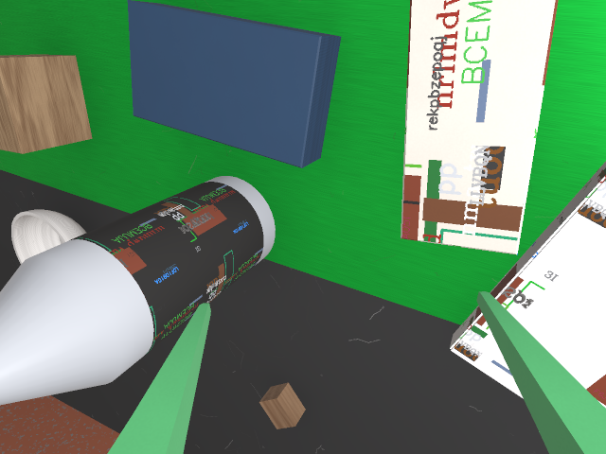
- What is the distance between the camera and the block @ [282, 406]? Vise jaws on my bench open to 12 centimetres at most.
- 32.1 centimetres.
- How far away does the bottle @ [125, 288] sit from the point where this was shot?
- 17.9 centimetres.
